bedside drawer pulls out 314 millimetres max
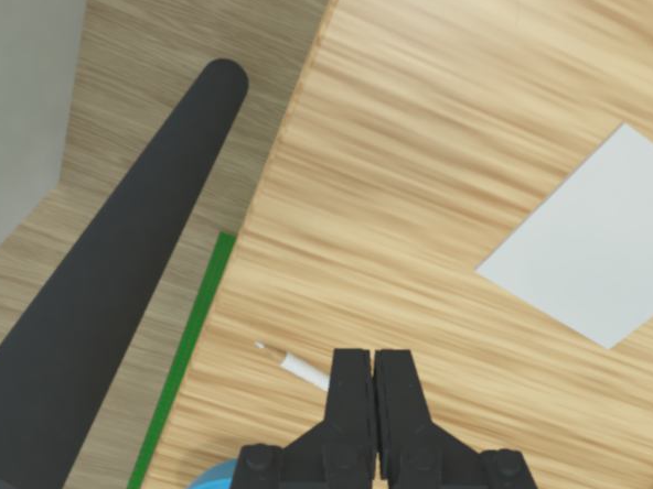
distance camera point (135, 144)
About 1123 millimetres
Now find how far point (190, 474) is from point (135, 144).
About 898 millimetres
